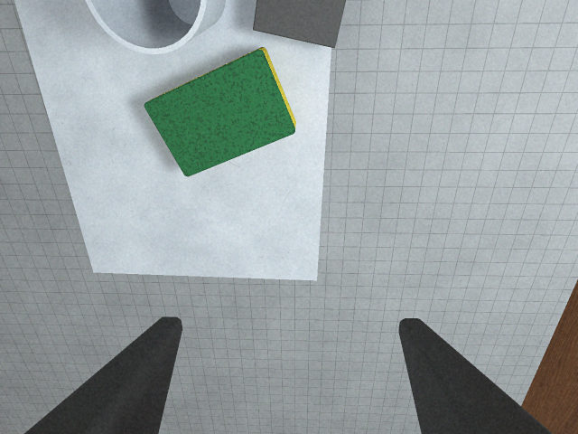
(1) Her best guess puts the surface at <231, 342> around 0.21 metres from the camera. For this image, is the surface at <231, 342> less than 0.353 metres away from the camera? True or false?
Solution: false
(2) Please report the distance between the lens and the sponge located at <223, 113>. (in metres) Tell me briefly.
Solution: That's 0.302 metres.
